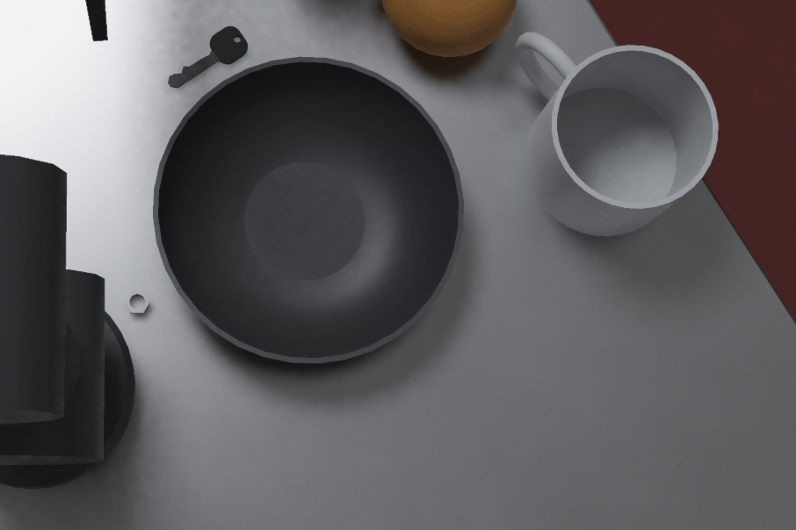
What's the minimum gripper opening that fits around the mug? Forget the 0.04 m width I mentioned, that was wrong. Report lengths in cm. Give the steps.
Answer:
Distance from the camera: about 123.7 cm
Edges: (529, 134), (717, 134)
Apparent size = 717 - 529 = 188 px
Focal length: about 2220 px
Actual size = distance from the camera * apparent size / focal length = 123.7 * 188 / 2220 = 10.5 cm
